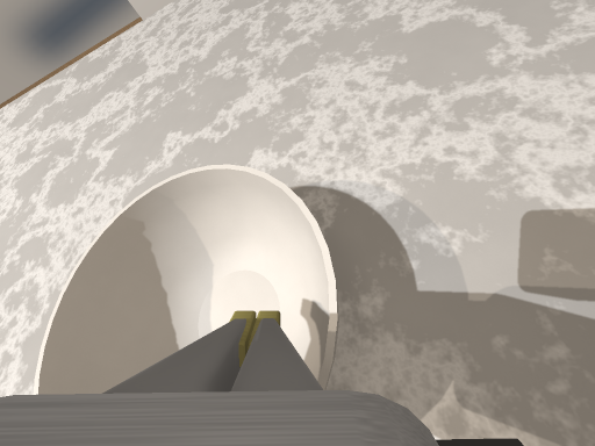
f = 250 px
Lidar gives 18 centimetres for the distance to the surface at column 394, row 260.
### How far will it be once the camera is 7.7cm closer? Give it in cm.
That would be 10.3cm.

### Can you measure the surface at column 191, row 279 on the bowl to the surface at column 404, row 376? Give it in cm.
I get 17.7cm.

